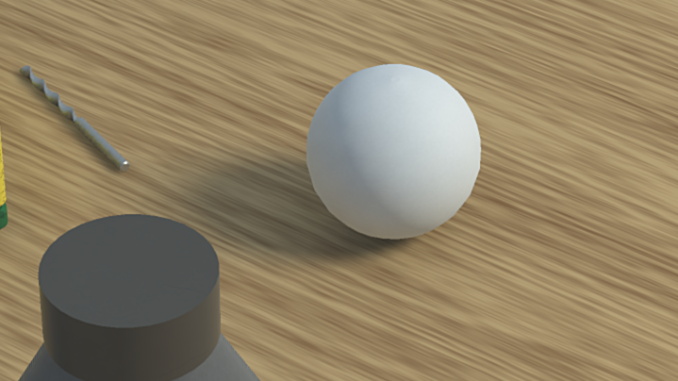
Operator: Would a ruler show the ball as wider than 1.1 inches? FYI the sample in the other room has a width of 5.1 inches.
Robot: yes
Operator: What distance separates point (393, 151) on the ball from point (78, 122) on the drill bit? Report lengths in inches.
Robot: The vector from point (393, 151) on the ball to point (78, 122) on the drill bit has a length of 4 inches.
